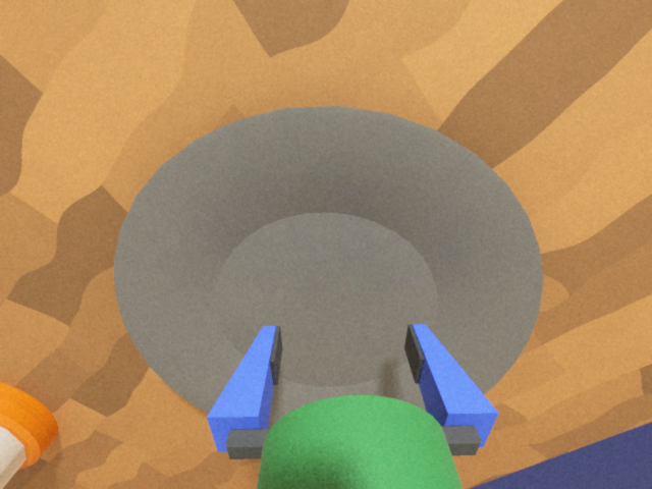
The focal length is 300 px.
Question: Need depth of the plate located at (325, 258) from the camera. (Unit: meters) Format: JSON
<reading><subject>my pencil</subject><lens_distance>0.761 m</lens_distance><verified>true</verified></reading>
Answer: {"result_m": 0.157}

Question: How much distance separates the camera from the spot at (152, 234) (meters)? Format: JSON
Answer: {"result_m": 0.142}

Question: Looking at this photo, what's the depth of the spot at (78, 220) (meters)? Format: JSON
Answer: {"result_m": 0.156}

